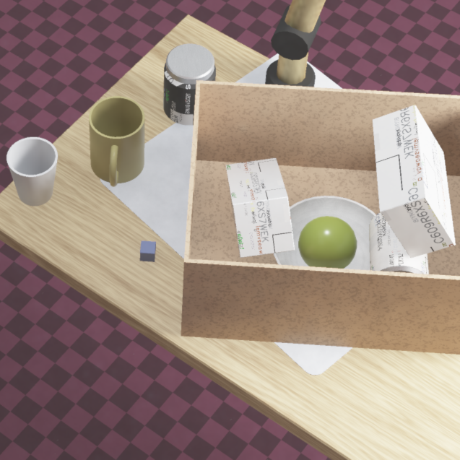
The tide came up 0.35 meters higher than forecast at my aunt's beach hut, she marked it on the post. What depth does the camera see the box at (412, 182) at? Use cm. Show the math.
True size ≈ 19.1 cm
Edge pixels: (402, 109), (421, 254)
Size in pixels = √((421 - 402)² + (254 - 109)²) = 146 px
Focal length ≈ 1420 px
Distance from the camera = focal length × true size / size in pixels = 1420 × 19.1 / 146 = 185.8 cm
